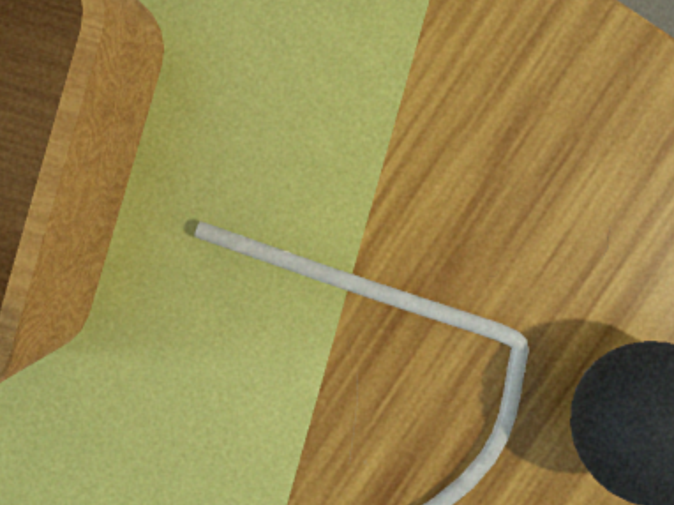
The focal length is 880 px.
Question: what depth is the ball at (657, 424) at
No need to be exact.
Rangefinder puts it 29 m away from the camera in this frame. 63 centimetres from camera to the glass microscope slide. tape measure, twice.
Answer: 29 m can't be right. It looks like about 29 centimetres.

